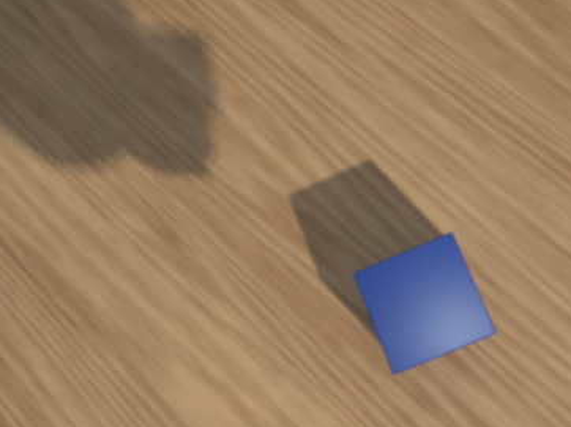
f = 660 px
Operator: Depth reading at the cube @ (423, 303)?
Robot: 18.2 cm
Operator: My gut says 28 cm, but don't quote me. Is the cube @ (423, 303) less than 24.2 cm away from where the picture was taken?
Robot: yes
